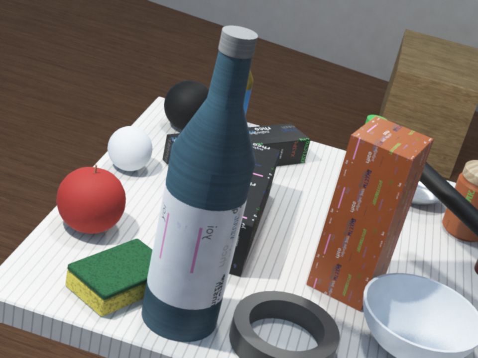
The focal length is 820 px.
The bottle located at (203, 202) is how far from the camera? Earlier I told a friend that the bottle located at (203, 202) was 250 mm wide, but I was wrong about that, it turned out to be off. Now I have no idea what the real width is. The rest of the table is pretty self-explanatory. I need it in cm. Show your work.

Physical size ≈ 7.4 cm
Endpoints: (166, 175), (248, 192)
Apparent size = √((248 − 166)² + (192 − 175)²) = 84 px
Distance from the camera = focal length × physical size / apparent size = 820 × 7.4 / 84 = 72.2 cm
